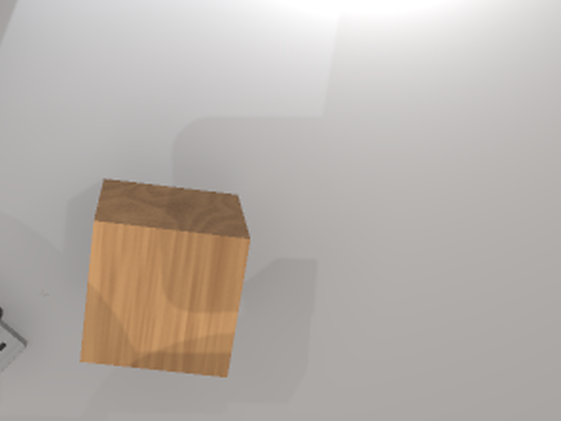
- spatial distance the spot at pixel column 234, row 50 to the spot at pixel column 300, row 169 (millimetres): 31
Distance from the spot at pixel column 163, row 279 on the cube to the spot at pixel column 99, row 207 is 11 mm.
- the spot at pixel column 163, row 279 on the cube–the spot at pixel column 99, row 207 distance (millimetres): 11
